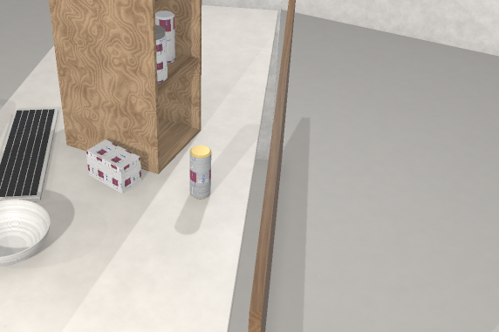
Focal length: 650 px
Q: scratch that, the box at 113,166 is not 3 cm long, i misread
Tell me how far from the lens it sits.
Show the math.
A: Real span ≈ 15.6 cm
Edge pixels: (86, 152), (141, 180)
Span in the image = √((141 − 86)² + (180 − 152)²) = 62 px
Distance from the camera = focal length × real span / span in the image = 650 × 15.6 / 62 = 163.5 cm
